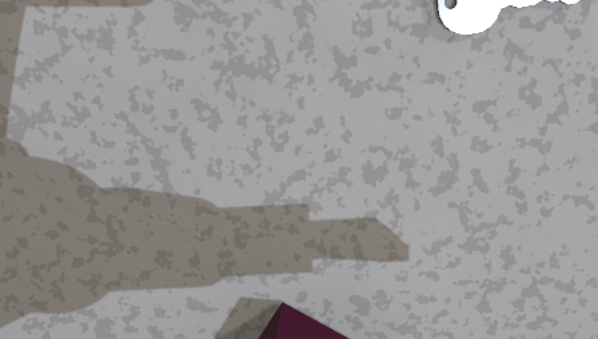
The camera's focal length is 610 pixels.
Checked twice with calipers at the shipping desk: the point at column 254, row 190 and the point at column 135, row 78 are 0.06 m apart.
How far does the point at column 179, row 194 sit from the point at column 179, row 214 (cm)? 0.8 centimeters.
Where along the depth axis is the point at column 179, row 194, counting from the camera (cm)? 24.6 centimeters.
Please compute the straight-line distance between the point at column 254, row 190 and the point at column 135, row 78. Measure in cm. 6 centimeters.
